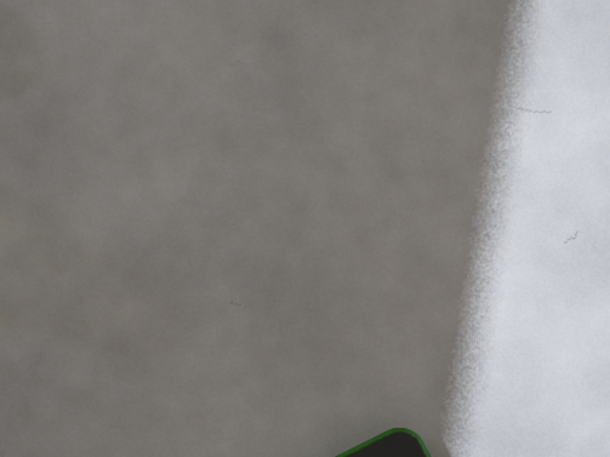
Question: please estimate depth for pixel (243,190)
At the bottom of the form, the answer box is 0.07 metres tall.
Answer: About 1.44 metres.

